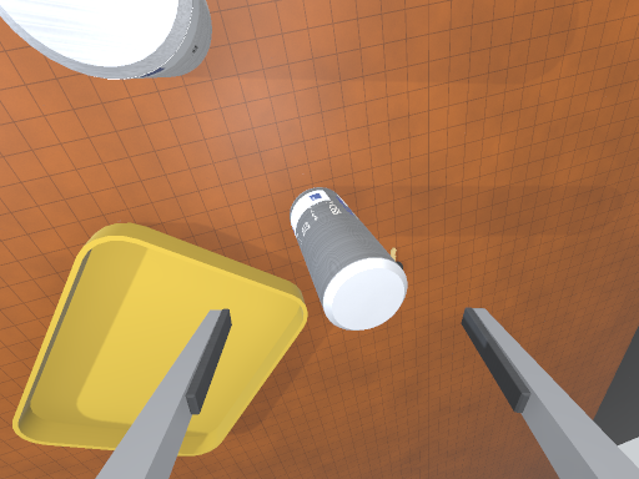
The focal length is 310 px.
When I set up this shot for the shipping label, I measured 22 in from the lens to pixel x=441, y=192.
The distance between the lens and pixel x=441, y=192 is 22 in.
